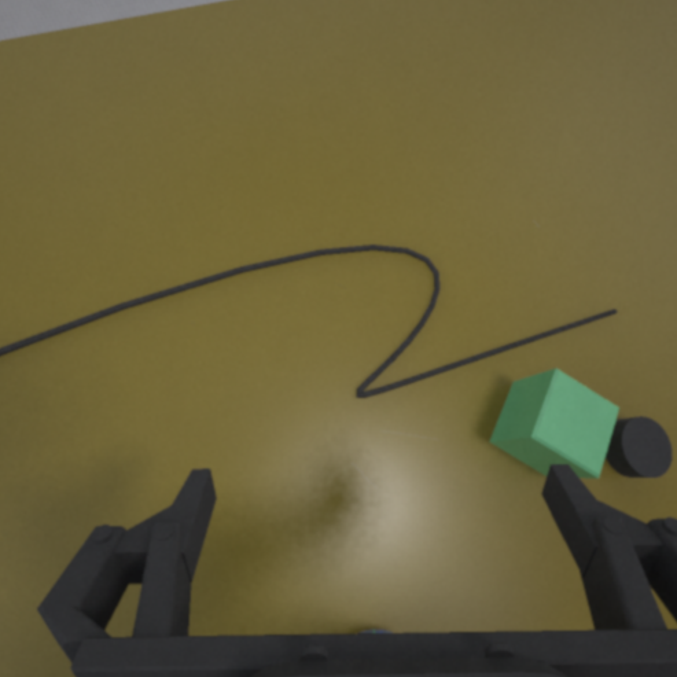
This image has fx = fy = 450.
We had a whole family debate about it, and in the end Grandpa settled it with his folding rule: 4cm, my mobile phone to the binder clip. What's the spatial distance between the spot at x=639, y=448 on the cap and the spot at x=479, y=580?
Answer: 12.4cm
